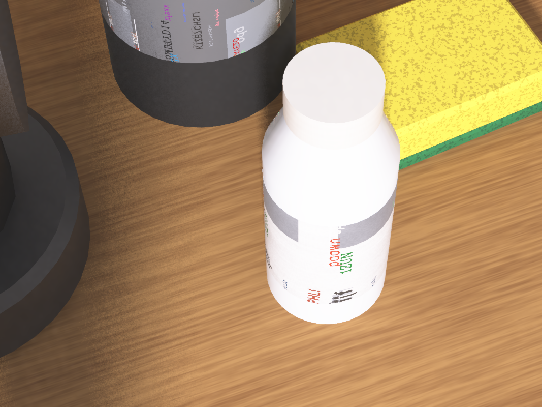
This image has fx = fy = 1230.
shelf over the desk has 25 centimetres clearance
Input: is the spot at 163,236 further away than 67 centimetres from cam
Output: no
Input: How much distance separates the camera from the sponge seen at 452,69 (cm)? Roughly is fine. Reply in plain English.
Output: The depth is 47 centimetres.
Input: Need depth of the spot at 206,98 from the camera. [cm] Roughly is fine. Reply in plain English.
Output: Close to 47 centimetres.
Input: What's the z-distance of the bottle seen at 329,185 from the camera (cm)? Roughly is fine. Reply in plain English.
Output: Depth: 37 centimetres.
